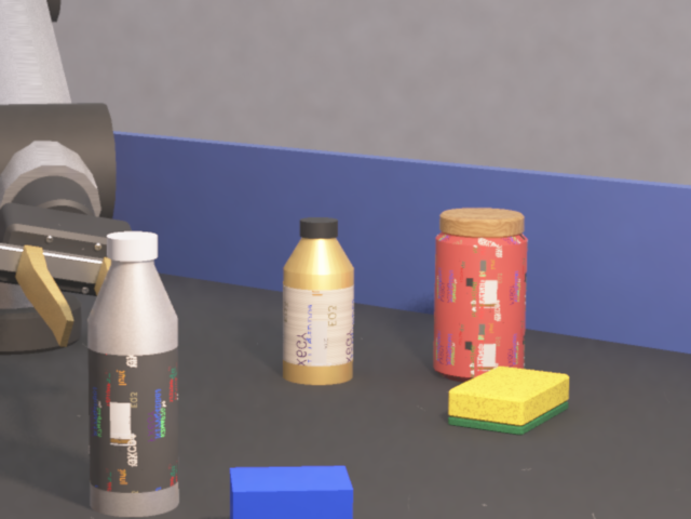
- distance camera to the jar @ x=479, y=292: 57.7 inches
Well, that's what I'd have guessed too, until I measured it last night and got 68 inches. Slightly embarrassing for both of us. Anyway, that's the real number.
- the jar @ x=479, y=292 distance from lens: 68 inches
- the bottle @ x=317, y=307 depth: 67.9 inches
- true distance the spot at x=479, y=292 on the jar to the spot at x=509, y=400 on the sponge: 7.2 inches
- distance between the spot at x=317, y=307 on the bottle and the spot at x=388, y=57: 138.2 inches
